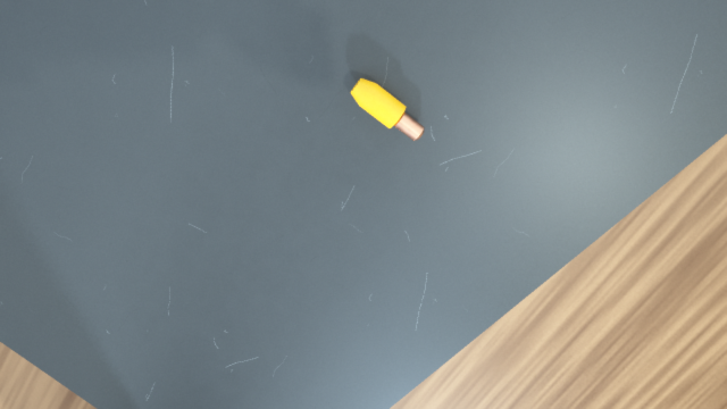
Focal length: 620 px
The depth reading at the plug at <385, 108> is 283 millimetres.
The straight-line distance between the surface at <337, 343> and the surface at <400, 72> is 154 millimetres.
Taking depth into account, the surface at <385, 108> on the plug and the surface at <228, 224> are 104 millimetres apart.
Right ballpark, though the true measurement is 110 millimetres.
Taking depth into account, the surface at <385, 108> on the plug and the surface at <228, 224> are 110 millimetres apart.
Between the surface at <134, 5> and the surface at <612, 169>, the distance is 254 millimetres.
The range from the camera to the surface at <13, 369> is 382 millimetres.
